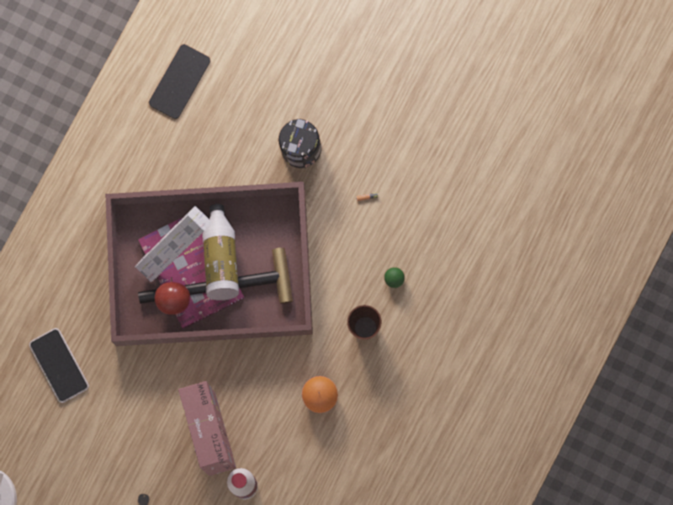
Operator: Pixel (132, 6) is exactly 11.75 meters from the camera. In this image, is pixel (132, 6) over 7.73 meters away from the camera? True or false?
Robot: true
